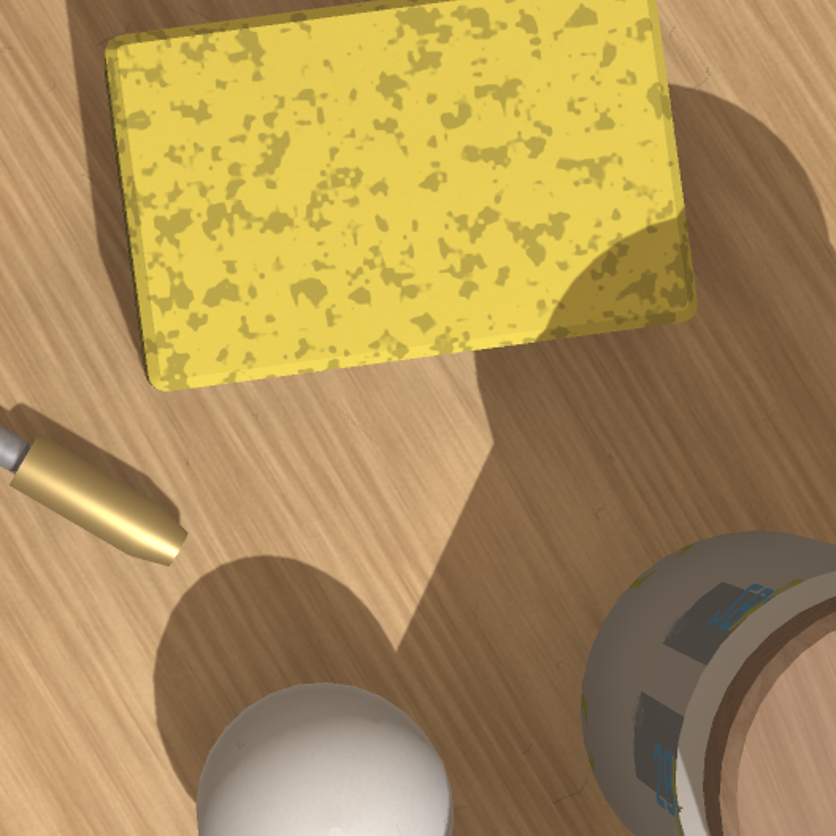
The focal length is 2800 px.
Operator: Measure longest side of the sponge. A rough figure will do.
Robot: Roughly 4 inches
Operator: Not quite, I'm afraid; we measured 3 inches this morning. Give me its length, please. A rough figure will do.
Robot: 3 inches
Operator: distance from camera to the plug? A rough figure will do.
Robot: Roughly 16 inches
